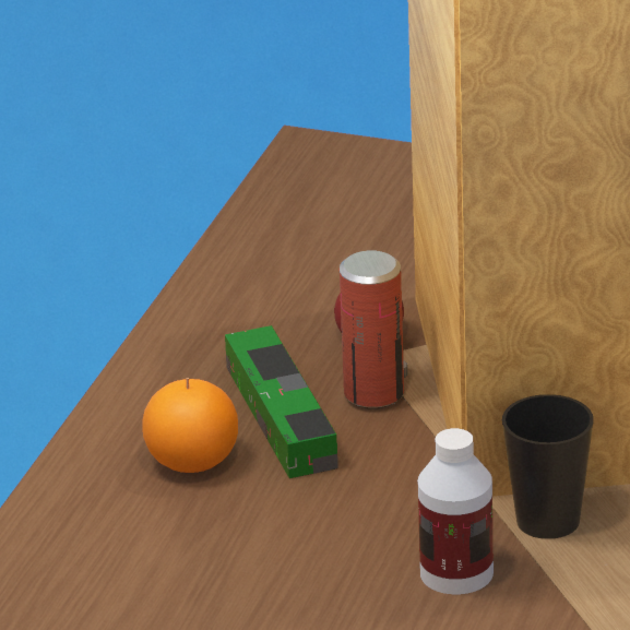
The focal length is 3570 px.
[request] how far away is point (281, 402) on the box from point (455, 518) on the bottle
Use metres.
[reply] 0.28 meters
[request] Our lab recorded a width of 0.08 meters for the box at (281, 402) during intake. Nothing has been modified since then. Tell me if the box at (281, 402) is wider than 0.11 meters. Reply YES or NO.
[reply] NO
